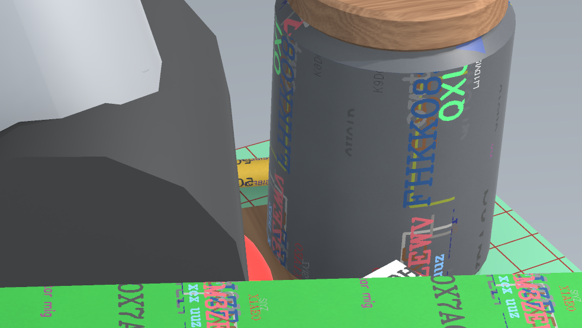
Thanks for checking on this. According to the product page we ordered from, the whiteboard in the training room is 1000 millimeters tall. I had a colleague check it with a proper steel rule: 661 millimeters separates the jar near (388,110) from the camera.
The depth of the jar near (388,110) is 661 millimeters.
